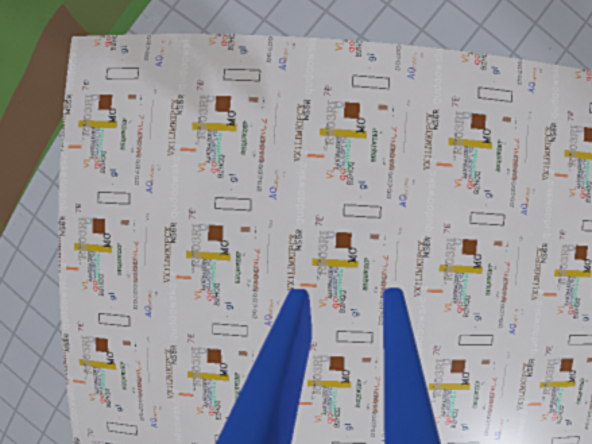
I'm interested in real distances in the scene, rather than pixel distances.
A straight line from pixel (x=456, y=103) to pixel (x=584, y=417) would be 172 mm long.
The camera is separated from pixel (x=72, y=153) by 236 mm.
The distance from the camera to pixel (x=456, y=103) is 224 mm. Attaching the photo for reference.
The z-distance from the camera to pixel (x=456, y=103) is 224 mm.
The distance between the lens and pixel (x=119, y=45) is 231 mm.
